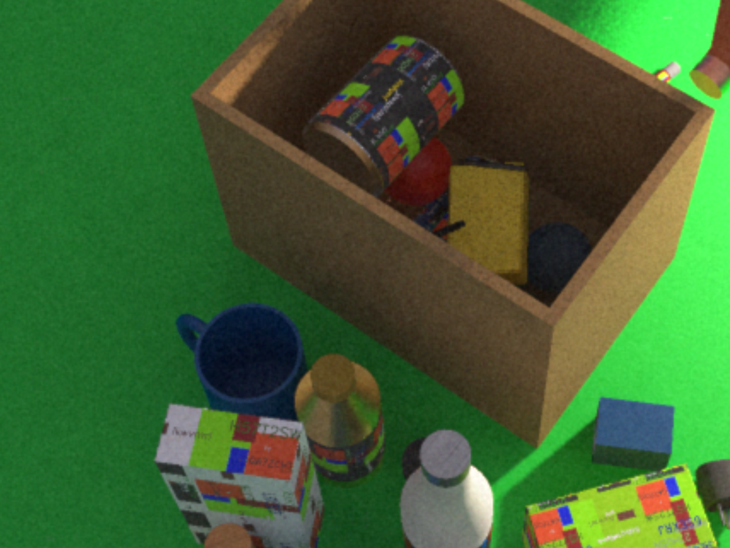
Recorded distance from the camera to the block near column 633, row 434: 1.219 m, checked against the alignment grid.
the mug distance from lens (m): 1.288
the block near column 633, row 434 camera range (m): 1.219
